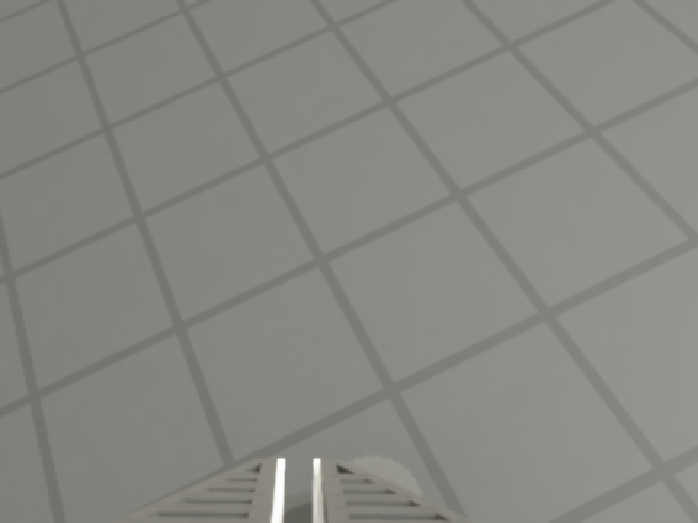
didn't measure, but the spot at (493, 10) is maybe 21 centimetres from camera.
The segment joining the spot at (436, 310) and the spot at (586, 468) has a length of 6.1 centimetres.
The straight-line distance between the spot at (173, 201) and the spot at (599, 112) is 15.5 centimetres.
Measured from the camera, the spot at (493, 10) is 28.5 centimetres away.
